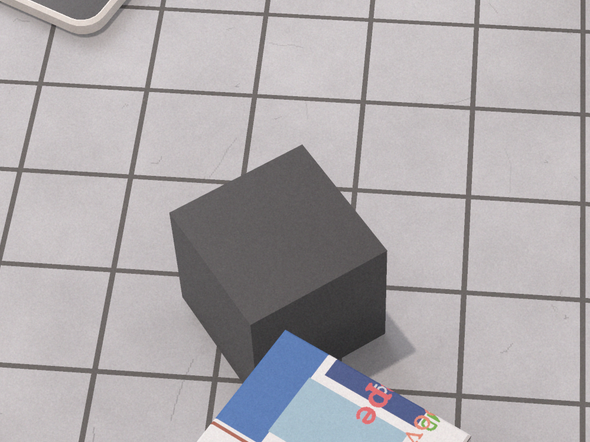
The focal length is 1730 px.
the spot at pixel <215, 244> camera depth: 579 millimeters
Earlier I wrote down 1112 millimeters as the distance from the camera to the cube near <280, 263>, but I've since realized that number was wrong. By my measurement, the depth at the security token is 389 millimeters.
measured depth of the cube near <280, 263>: 574 millimeters
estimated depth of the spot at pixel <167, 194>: 657 millimeters
